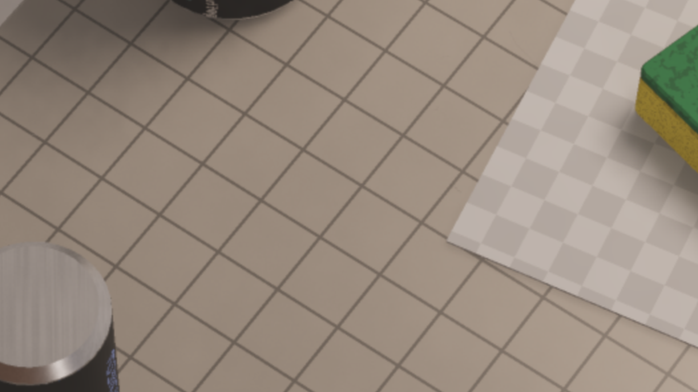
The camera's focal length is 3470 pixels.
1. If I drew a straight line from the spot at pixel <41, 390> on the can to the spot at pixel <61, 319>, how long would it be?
2.4 cm
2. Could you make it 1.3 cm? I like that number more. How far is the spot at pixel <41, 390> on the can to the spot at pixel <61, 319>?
2.4 cm
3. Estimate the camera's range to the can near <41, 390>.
112.7 cm
